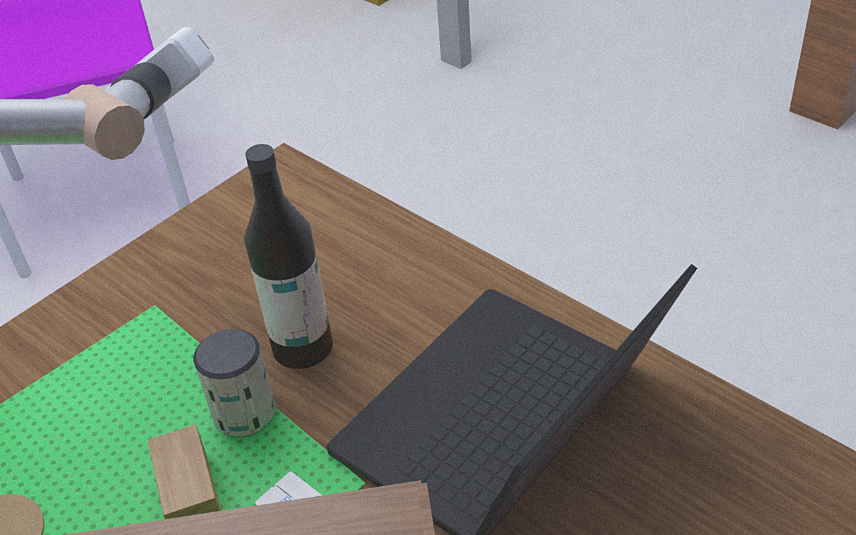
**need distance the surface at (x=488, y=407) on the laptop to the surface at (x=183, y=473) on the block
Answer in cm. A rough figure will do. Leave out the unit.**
34

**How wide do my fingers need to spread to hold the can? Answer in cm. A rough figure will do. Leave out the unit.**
7

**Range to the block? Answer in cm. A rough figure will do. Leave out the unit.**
111

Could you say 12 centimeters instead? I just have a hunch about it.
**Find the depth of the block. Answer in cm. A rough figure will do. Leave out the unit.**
111

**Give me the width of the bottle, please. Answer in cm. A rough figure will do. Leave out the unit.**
7

